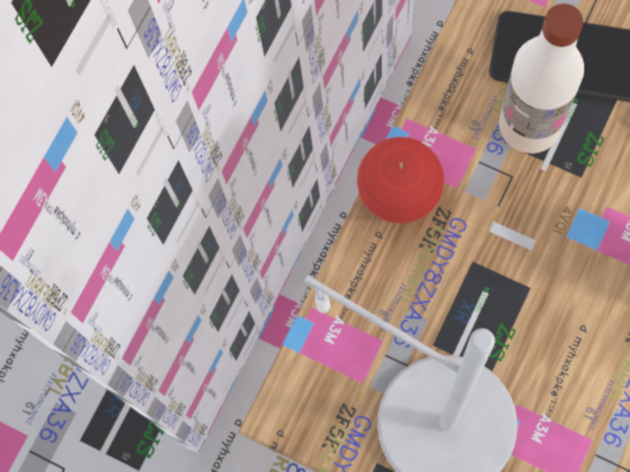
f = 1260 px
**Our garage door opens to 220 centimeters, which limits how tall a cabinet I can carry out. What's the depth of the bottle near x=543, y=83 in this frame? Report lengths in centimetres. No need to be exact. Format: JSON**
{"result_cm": 106}

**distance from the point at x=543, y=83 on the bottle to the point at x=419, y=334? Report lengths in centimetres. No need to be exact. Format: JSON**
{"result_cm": 26}

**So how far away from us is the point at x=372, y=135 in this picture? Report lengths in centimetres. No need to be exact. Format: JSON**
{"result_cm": 208}

